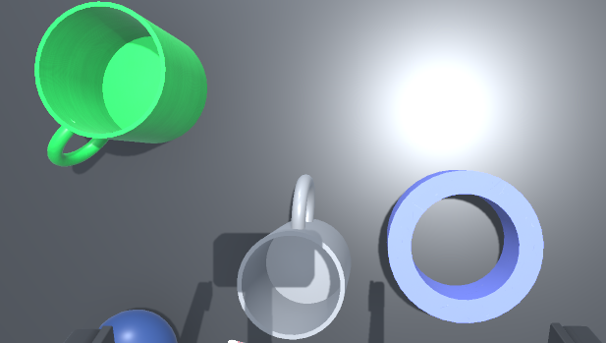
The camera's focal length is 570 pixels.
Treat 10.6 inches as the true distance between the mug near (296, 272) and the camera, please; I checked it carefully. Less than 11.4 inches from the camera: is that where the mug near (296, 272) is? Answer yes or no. Yes
